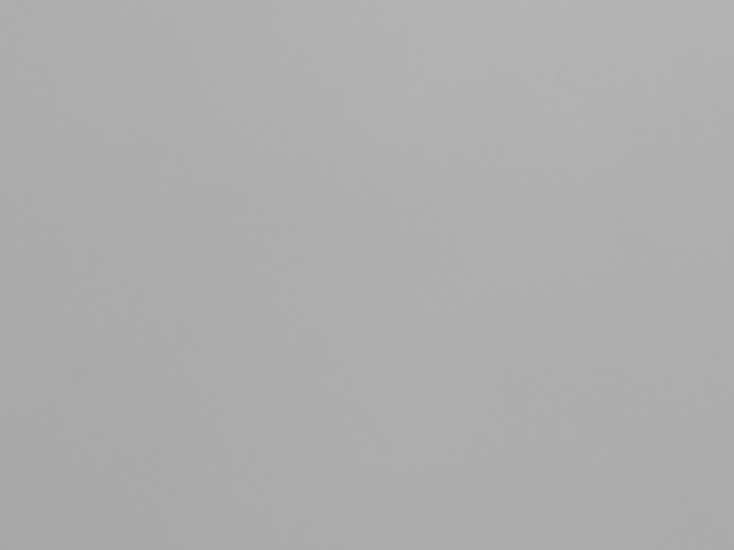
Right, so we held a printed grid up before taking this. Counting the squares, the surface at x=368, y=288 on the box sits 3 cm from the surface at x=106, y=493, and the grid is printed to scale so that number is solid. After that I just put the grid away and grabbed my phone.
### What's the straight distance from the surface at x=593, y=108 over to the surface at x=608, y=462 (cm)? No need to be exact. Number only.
3

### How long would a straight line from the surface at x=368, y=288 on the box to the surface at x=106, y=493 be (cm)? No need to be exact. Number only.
3

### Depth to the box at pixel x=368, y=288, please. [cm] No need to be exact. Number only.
10

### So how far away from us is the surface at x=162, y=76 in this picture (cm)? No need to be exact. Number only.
9

